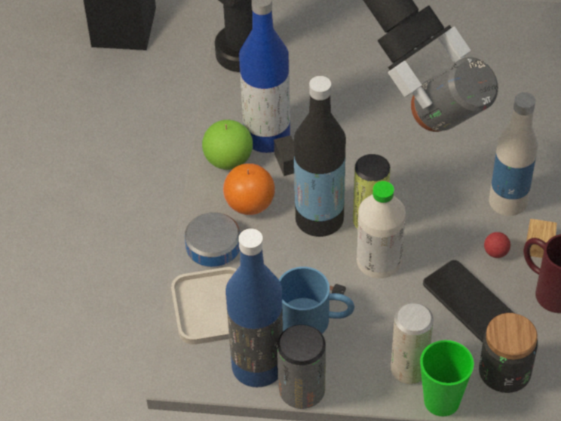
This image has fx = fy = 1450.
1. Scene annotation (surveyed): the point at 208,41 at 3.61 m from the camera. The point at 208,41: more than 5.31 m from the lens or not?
nope
